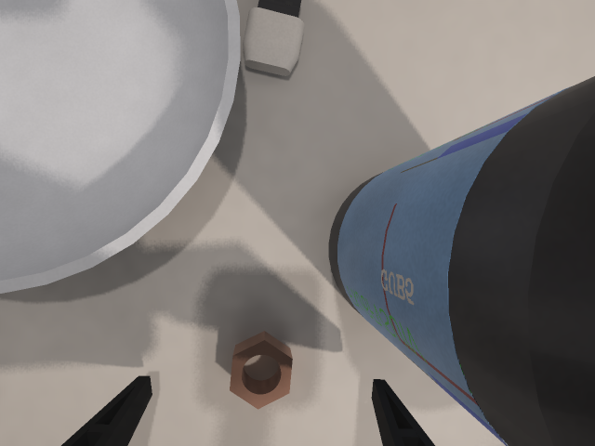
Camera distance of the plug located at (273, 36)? 11.5 centimetres.
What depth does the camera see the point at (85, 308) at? 11.5 centimetres.
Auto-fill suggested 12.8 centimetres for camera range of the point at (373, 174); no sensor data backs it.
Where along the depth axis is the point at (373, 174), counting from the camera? 12.6 centimetres.
